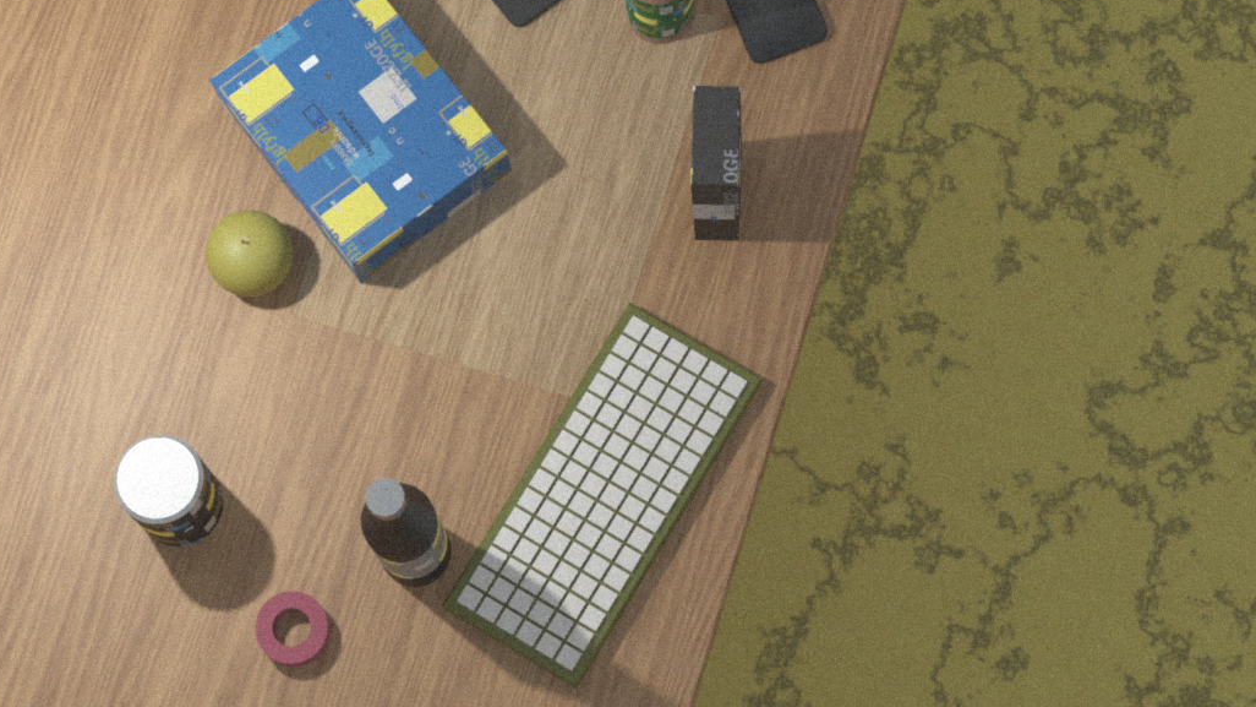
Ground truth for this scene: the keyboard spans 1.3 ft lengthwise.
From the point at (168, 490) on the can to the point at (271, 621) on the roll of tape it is 0.6 ft.
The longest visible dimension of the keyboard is 1.3 ft.
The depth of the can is 11.5 ft.
